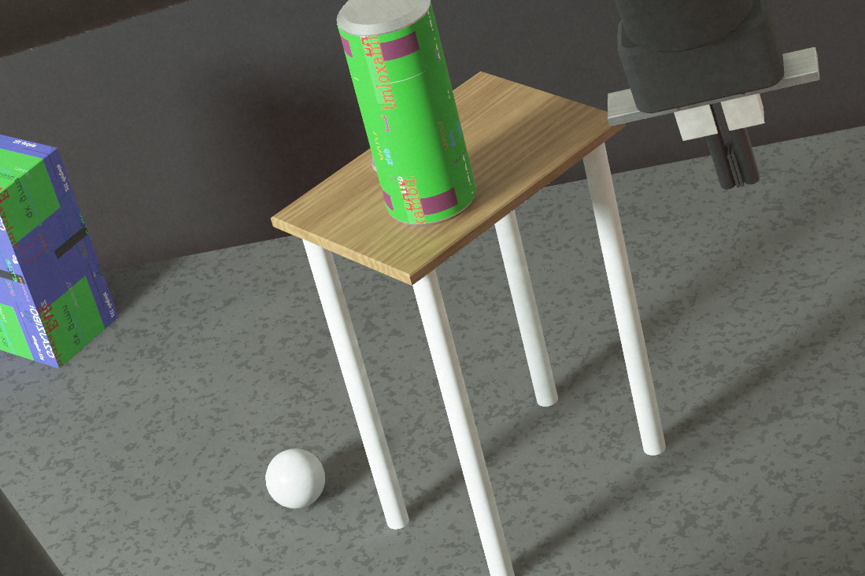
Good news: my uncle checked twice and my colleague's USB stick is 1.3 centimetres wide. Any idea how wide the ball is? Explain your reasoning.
Depth ~ 149.0 cm
Edges: (266, 478), (324, 478)
Span in pixels = 324 - 266 = 58 px
Focal length ~ 2250 px
Real span = depth * span in pixels / focal length = 149.0 * 58 / 2250 = 3.8 cm
